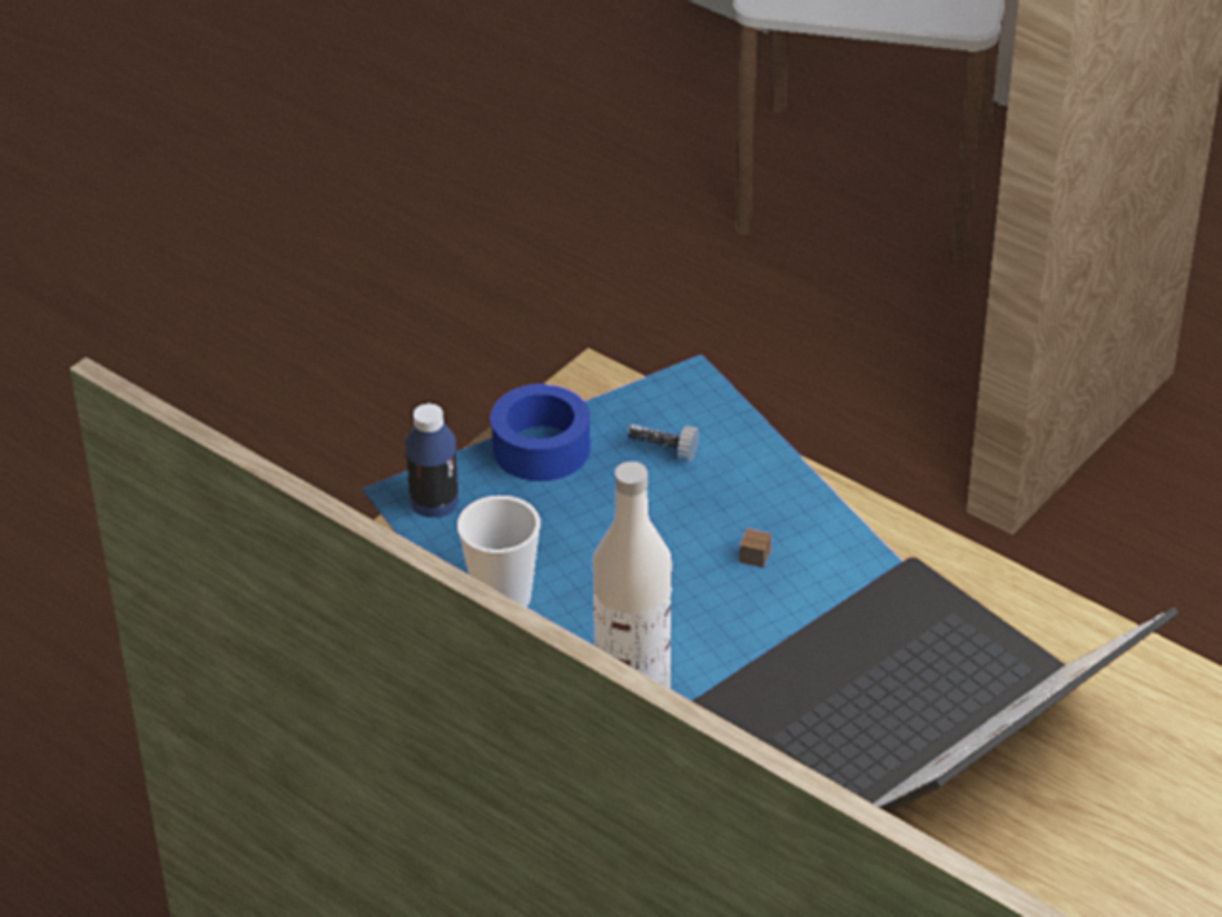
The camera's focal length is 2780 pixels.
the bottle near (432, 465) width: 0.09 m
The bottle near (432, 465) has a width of 0.09 m.
